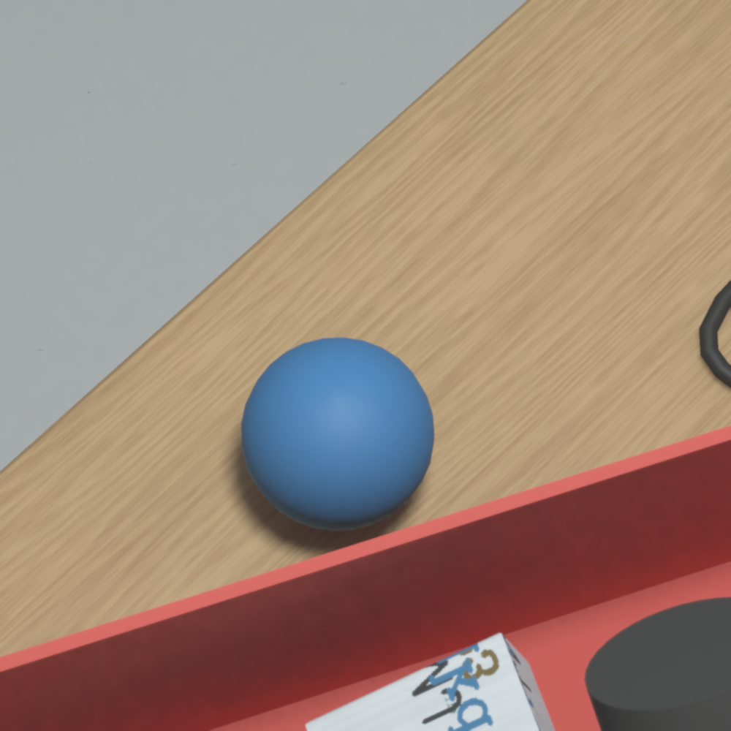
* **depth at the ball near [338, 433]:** 92.9 cm
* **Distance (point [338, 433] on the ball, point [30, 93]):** 103.8 cm
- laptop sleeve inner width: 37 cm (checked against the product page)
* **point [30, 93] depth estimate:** 192.1 cm
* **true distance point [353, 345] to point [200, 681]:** 12.9 cm
